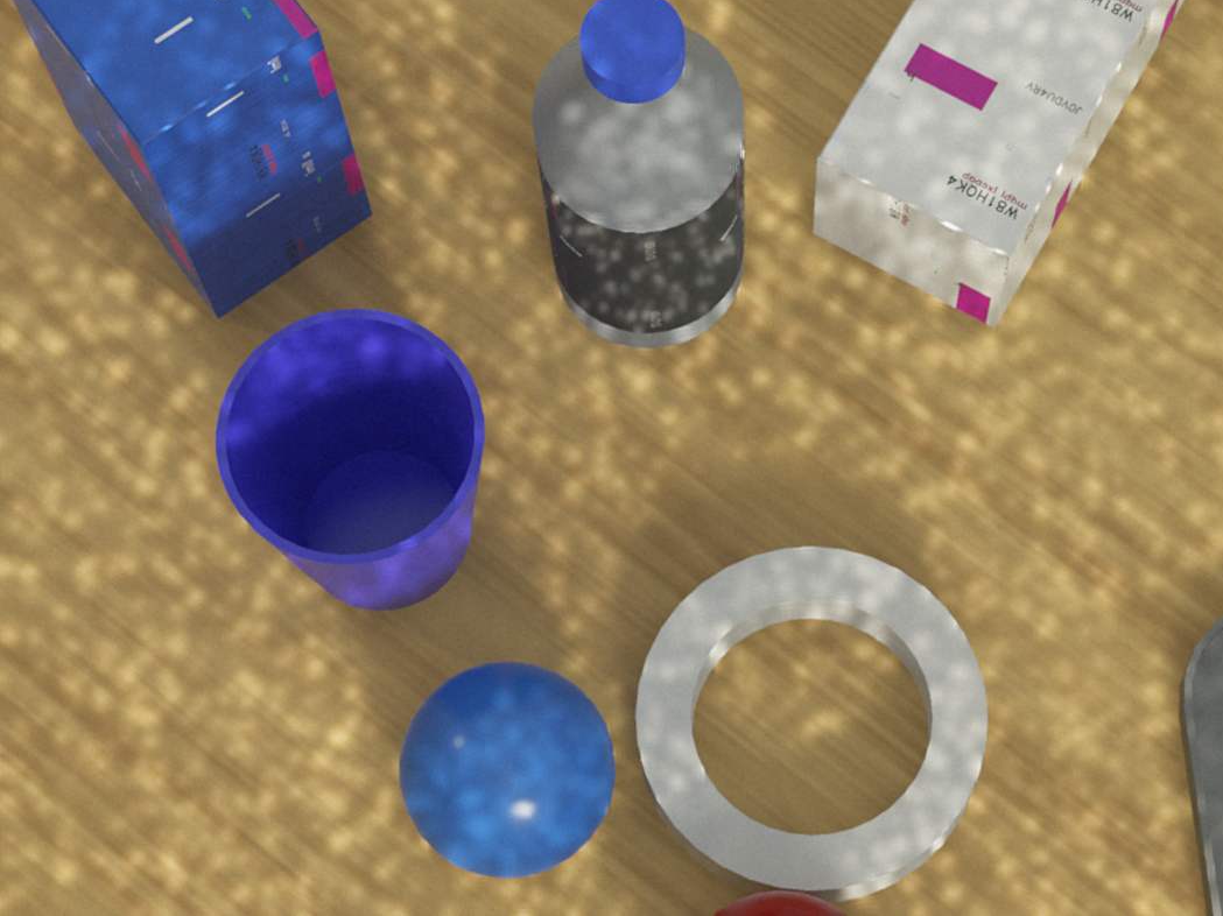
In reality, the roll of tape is 11 centimeters wide.
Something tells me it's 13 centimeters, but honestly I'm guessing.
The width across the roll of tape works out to 11 centimeters.
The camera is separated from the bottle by 95 centimeters.
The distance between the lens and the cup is 106 centimeters.
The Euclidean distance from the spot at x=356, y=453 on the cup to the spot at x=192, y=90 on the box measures 16 centimeters.
